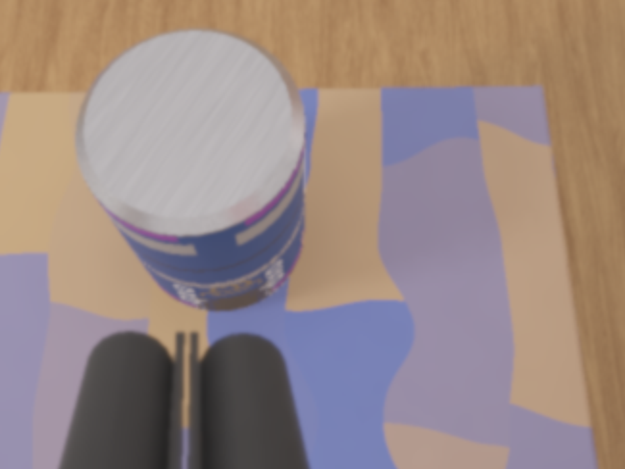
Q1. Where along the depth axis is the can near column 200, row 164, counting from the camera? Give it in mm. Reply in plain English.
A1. Relative to the camera, the can near column 200, row 164 sits at a depth of 218 mm.

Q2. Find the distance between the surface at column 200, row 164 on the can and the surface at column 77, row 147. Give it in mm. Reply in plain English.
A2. Measured in 3D, the distance from the surface at column 200, row 164 on the can to the surface at column 77, row 147 is 41 mm.

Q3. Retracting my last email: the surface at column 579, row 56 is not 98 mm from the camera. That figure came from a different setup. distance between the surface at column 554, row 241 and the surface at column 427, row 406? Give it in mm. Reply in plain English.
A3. Measured in 3D, the distance from the surface at column 554, row 241 to the surface at column 427, row 406 is 89 mm.

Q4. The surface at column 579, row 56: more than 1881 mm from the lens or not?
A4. Nope.

